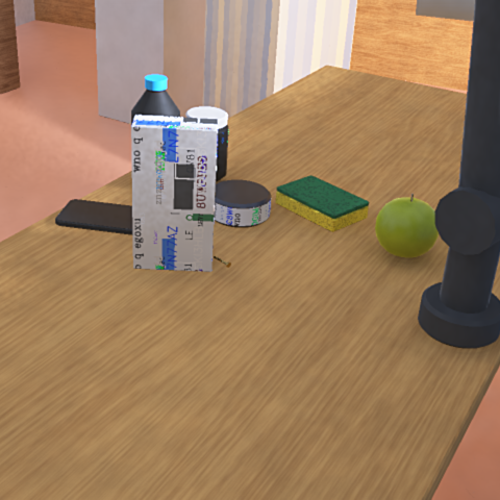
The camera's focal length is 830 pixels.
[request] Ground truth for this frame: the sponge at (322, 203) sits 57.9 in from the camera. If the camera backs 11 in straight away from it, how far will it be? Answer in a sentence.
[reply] Going by the figure you gave, it's 68.9 in.
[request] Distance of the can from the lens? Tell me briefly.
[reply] 56.2 in from the camera.
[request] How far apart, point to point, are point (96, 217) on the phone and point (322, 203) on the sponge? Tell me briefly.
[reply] 15.6 in
